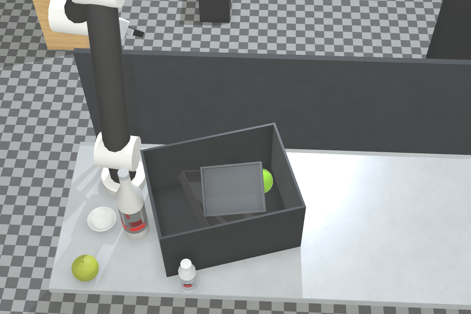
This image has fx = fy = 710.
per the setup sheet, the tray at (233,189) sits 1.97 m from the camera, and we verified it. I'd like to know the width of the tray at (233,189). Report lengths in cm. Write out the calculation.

Distance ≈ 197.0 cm (as stated)
Opposite edges: (202, 191), (263, 186)
Size in the image = √((263 − 202)² + (191 − 186)²) = 61 px
Real size = distance × size in the image ÷ focal length = 197.0 × 61 ÷ 710 = 16.9 cm
